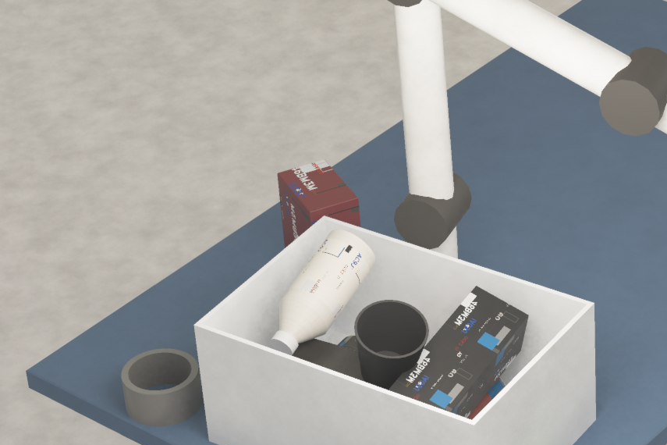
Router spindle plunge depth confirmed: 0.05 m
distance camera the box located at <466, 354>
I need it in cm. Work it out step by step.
Real size ≈ 9.2 cm
Edges: (435, 333), (495, 382)
Apparent size = √((495 - 435)² + (382 - 333)²) = 77 px
Focal length ≈ 2460 px
Depth = focal length × real size / apparent size = 2460 × 9.2 / 77 = 293.9 cm
